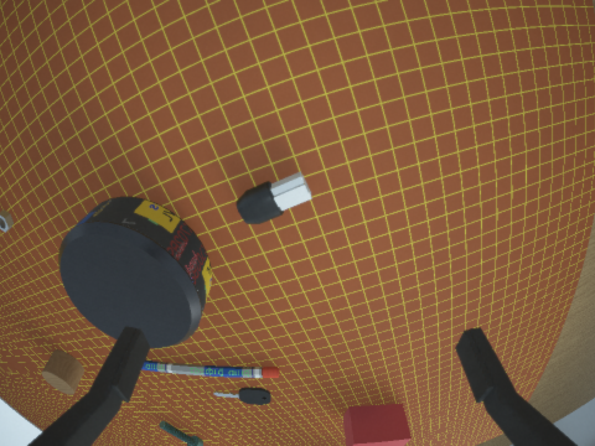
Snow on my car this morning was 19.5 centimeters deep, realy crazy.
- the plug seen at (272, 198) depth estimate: 13.5 centimeters
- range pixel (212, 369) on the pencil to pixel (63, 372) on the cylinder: 15.4 centimeters
